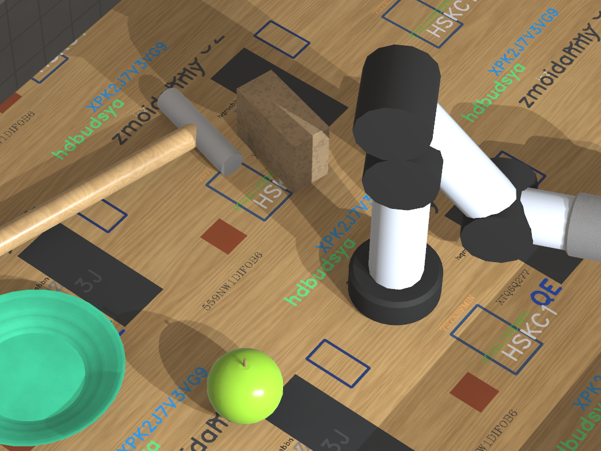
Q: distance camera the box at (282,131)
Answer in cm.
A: 202 centimetres
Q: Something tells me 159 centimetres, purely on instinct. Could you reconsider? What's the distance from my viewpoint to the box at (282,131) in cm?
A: 202 centimetres
